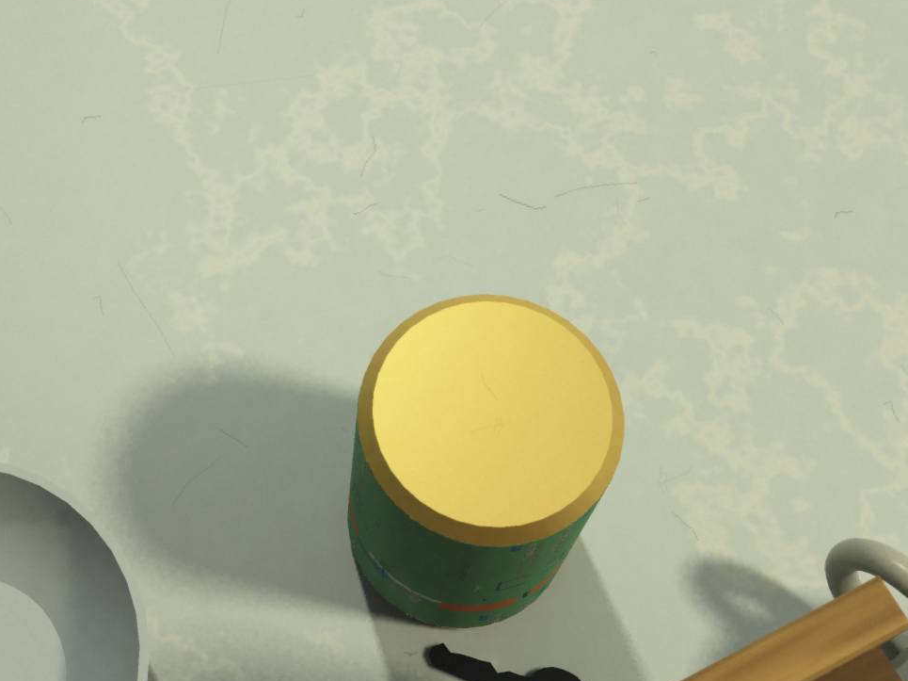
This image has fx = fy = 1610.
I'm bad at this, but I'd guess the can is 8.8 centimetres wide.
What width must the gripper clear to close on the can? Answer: 7.1 centimetres
